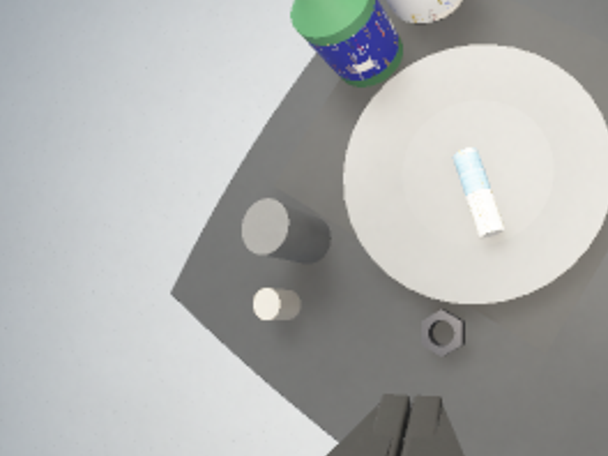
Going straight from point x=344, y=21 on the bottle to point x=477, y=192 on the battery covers 16.7 centimeters.
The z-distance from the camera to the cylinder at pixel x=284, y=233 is 37.6 centimeters.
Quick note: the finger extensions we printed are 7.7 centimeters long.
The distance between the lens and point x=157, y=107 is 164.8 centimeters.
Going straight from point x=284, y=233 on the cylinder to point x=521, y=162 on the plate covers 19.5 centimeters.
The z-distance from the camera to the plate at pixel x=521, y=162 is 36.9 centimeters.
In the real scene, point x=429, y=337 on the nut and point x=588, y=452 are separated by 15.9 centimeters, point to point.
